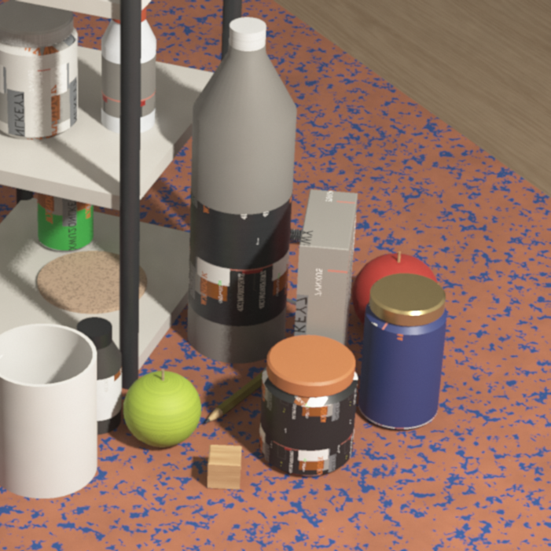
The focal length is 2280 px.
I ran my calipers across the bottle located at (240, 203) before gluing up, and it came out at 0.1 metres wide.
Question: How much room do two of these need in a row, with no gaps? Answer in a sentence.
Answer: It works out to 0.2 metres.

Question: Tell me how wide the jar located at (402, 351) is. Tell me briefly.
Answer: 0.08 metres

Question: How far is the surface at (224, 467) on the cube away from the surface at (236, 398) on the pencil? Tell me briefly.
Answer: Straight line: 0.14 metres.

